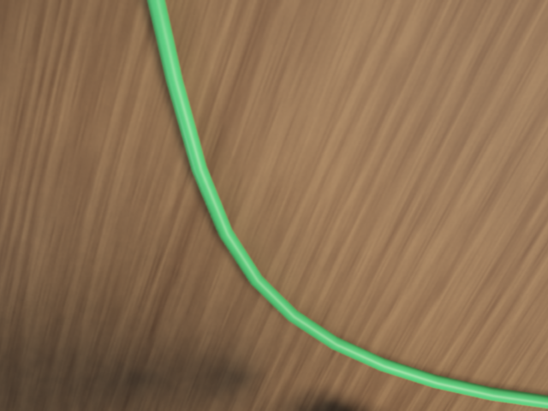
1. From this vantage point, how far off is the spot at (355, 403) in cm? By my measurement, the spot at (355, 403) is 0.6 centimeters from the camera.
That 0.6 centimeters doesn't fit this picture. I'd estimate 15 centimeters.
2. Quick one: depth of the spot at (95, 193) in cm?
12.1 centimeters
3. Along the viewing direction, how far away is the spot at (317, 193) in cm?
12.5 centimeters
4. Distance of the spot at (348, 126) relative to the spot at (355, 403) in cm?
8.4 centimeters
